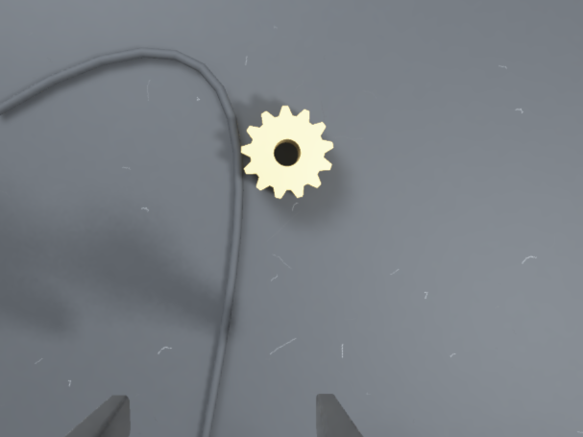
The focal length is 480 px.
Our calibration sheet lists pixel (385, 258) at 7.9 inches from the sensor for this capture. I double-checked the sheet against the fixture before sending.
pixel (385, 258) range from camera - 7.9 inches.
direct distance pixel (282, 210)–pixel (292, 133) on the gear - 1.4 inches.
